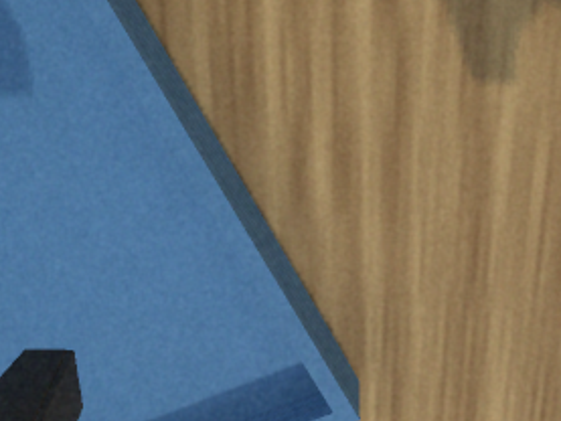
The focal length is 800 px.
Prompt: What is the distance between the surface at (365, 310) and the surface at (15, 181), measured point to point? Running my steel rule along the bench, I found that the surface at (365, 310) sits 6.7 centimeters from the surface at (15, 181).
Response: 6.7 centimeters

